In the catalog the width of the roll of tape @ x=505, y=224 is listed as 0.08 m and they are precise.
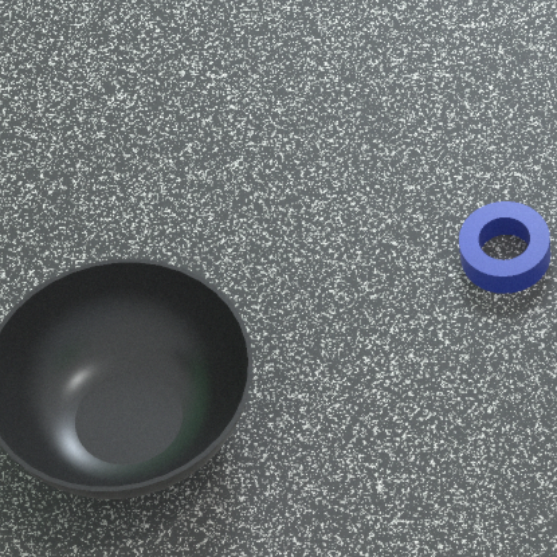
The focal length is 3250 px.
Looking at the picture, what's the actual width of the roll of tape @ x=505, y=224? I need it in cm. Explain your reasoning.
Actual span ≈ 8.0 cm (from the question)
So the width is 8.0 cm.
